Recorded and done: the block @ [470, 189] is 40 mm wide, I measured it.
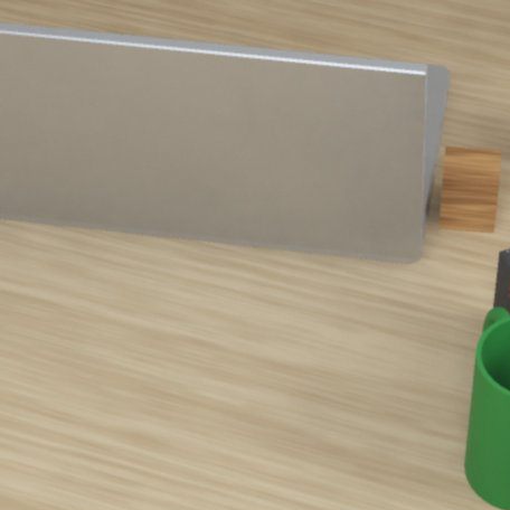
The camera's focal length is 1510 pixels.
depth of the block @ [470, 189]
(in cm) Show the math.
True size: about 4.0 cm (your figure)
Opposite edges: (441, 187), (498, 192)
Apparent size = sqrt((498 - 441)^2 + (192 - 187)^2) = 57 px
Distance from the camera = focal length * true size / apparent size = 1510 * 4.0 / 57 = 106.0 cm
